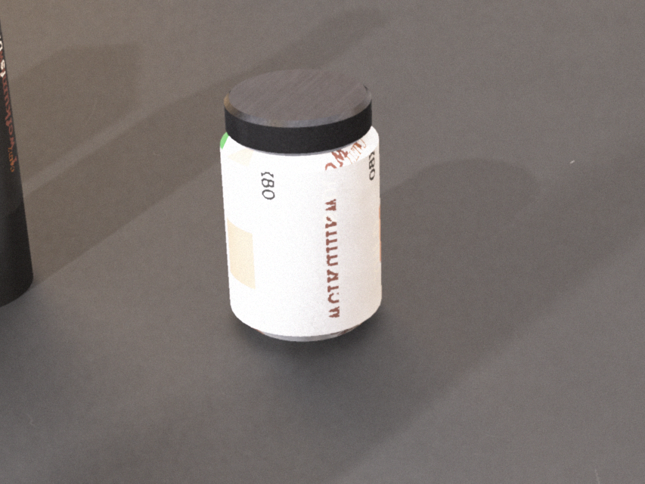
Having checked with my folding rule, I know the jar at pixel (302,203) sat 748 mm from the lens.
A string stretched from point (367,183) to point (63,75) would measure 432 mm.
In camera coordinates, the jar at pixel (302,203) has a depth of 748 mm.
